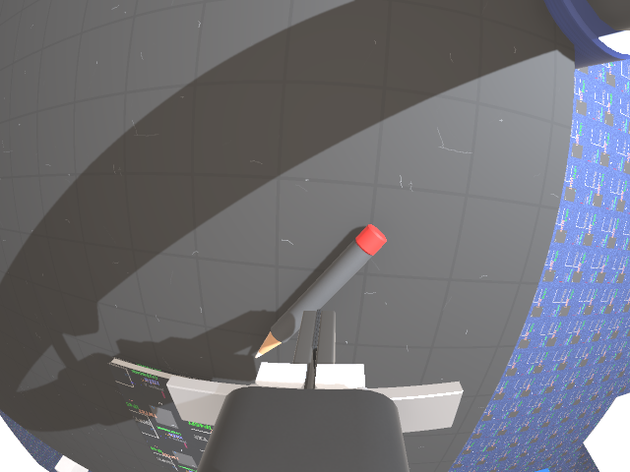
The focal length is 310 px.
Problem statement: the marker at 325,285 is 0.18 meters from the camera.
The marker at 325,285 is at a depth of 0.18 meters.
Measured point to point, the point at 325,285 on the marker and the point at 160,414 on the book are 0.23 meters apart.
